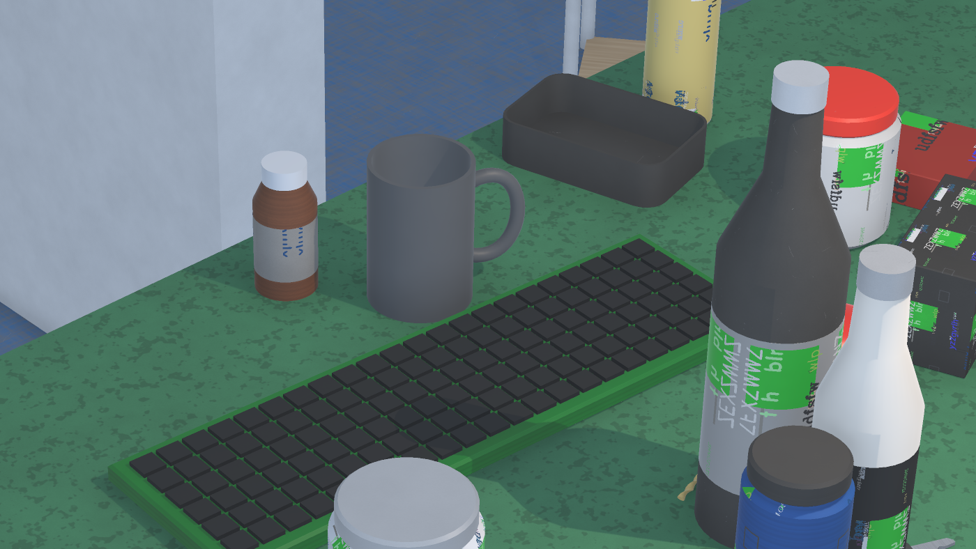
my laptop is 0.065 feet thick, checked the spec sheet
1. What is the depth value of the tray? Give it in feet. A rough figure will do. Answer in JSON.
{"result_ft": 6}
